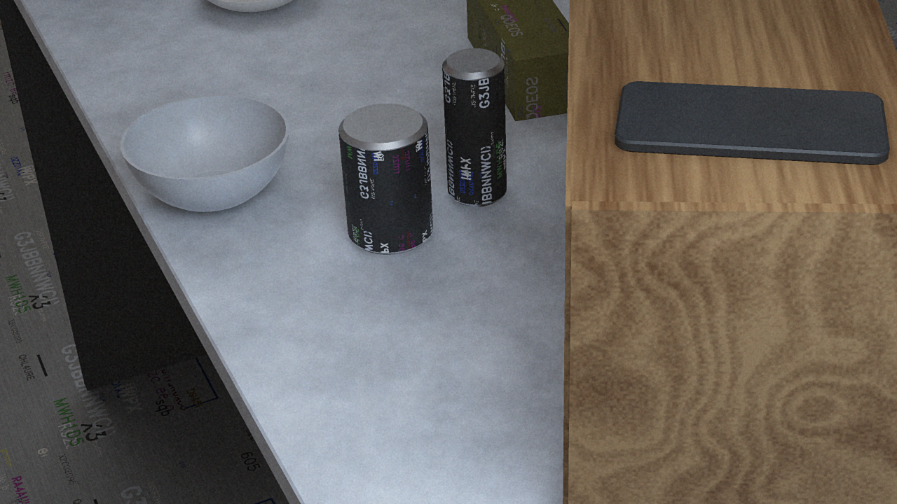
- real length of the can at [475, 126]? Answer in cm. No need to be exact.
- It's 14 centimeters long.
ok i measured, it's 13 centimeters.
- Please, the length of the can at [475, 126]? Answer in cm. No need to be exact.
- From what you told me, 13 centimeters.
